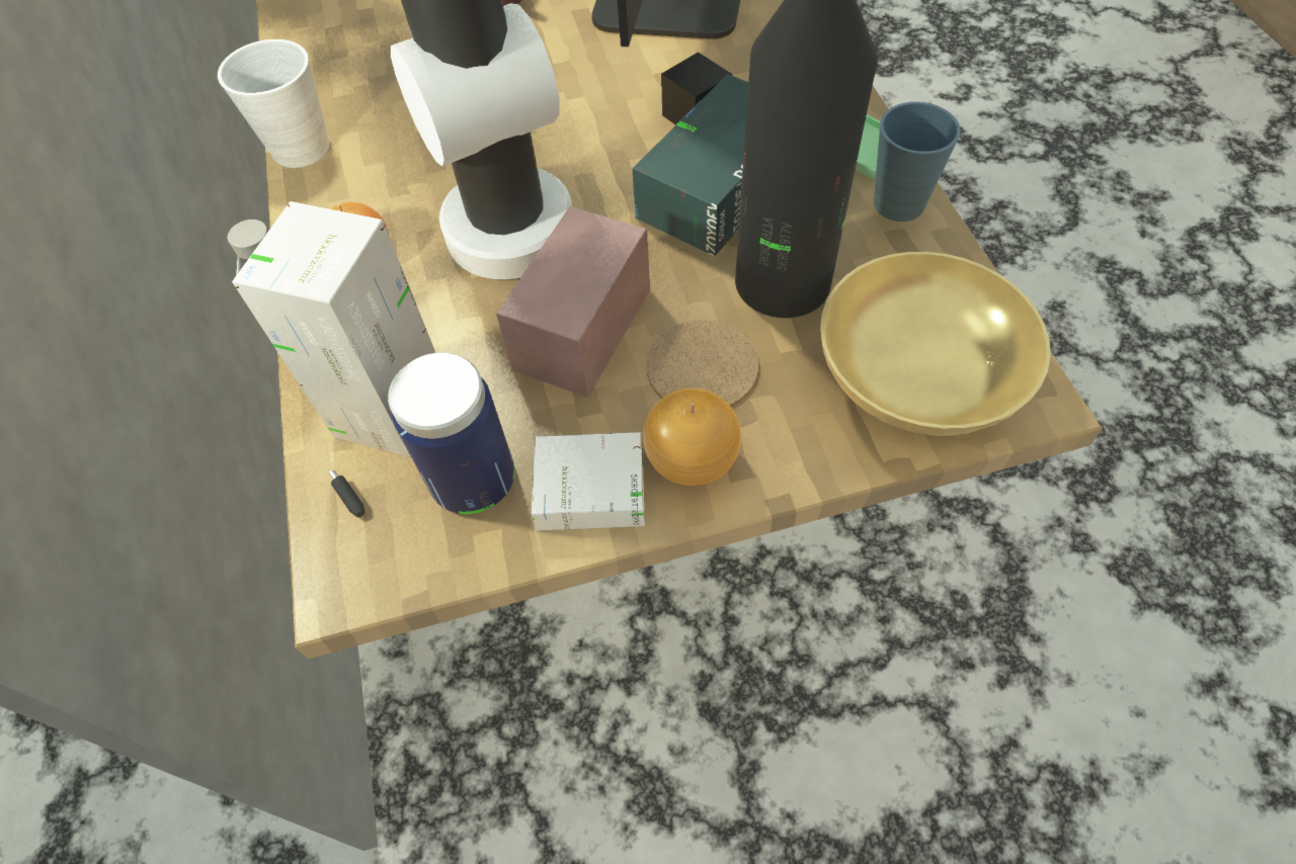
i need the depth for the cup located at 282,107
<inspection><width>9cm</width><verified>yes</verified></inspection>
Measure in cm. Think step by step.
Physical size: about 9.0 cm (given)
Edges: (249, 124), (313, 80)
Size in the image = sqrt((313 - 249)^2 + (124 - 80)^2) = 78 px
Focal length: about 870 px
Distance = focal length * physical size / size in the image = 870 * 9.0 / 78 = 100.4 cm
